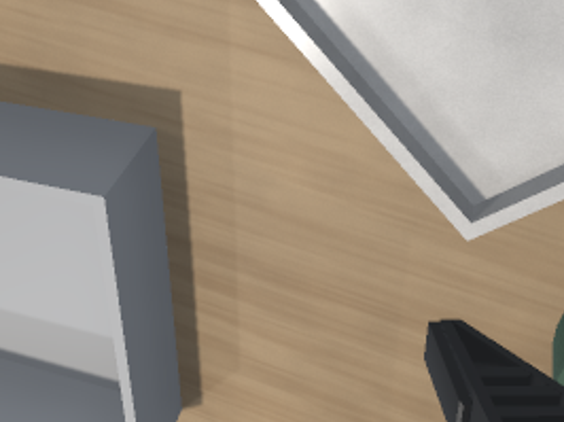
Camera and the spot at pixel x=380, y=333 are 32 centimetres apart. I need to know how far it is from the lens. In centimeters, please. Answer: 32 centimetres.
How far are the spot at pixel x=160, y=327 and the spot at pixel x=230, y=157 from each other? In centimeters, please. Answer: ~9 centimetres.
